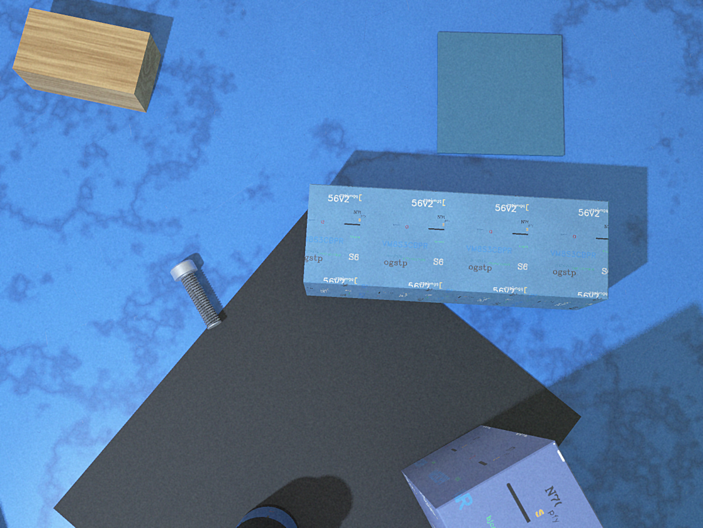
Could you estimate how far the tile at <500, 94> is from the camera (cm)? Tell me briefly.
The camera depth at the tile at <500, 94> is 65.1 cm.
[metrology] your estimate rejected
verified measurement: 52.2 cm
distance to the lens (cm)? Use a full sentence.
The distance from the camera to the tile at <500, 94> is 52.2 cm.
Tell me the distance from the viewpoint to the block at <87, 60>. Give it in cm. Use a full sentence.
The distance between the lens and the block at <87, 60> is 48.8 cm.
